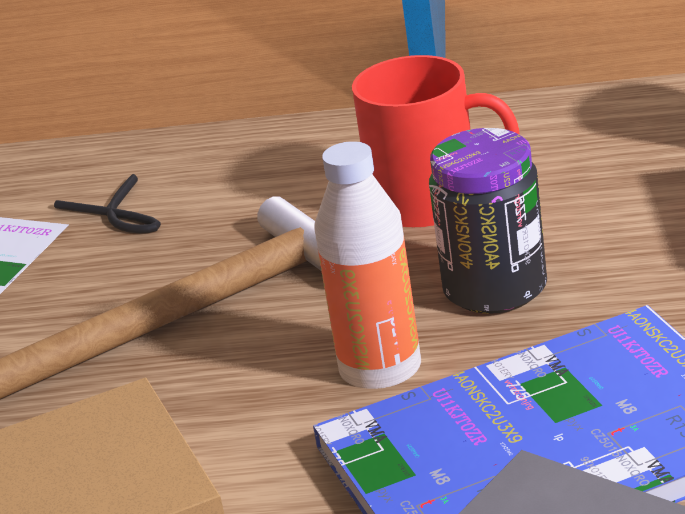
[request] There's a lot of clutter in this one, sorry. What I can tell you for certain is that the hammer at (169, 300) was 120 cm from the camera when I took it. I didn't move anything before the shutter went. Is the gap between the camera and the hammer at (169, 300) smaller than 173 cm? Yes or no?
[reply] yes
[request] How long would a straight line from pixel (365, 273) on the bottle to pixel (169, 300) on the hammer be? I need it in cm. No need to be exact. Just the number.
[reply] 19
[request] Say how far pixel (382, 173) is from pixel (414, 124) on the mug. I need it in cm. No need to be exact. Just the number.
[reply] 5
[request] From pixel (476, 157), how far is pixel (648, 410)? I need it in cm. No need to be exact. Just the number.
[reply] 21
